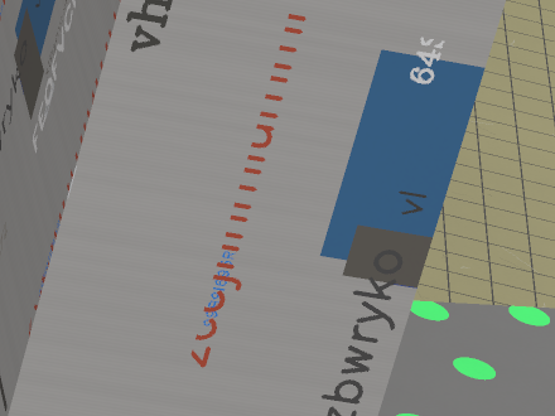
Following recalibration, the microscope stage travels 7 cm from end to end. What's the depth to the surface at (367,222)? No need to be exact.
It's roughly 71 cm from the lens.
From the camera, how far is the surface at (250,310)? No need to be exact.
I'd say 72 cm.
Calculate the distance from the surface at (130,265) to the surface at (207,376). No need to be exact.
I get 2 cm.
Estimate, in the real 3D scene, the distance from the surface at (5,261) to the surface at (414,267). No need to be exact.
It's about 7 cm.
